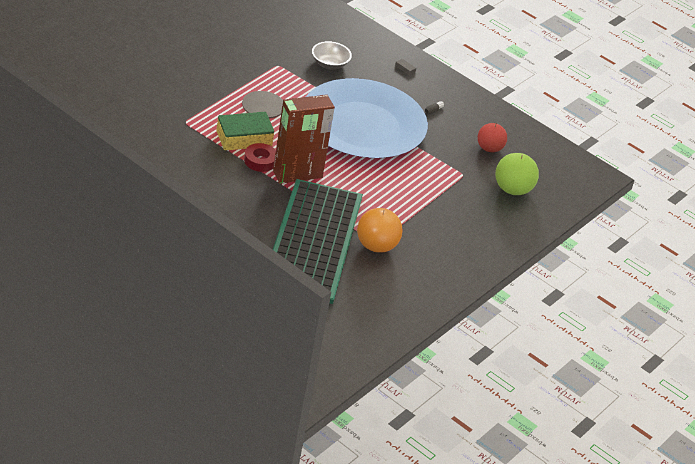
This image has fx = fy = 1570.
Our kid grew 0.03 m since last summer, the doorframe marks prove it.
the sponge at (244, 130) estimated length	0.11 m
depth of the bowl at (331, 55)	3.32 m
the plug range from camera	3.23 m
